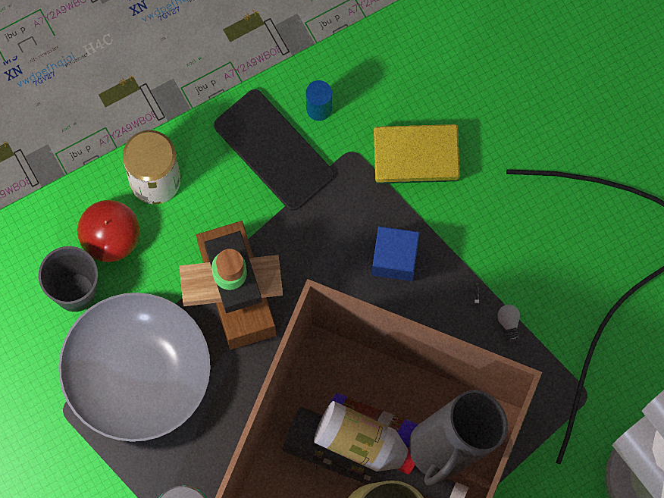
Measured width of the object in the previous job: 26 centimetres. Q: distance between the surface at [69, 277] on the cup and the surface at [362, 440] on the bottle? 48 centimetres
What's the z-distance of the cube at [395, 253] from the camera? 346 centimetres
